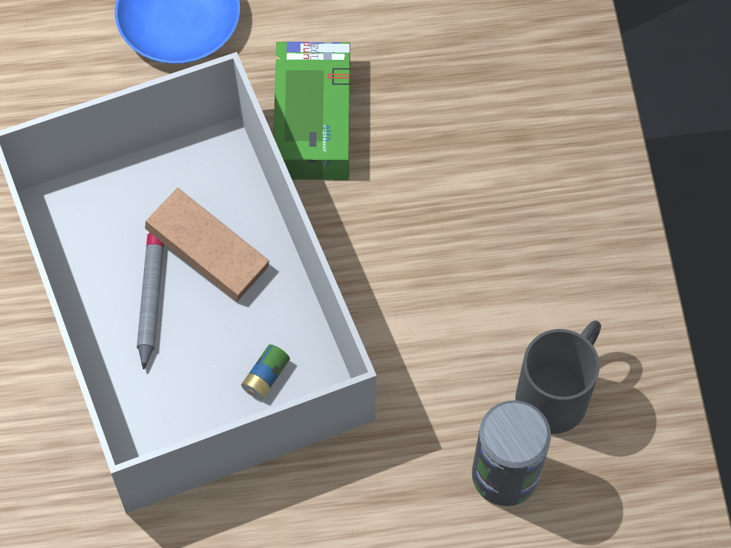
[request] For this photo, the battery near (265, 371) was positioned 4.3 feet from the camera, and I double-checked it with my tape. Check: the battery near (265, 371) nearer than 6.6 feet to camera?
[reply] Yes
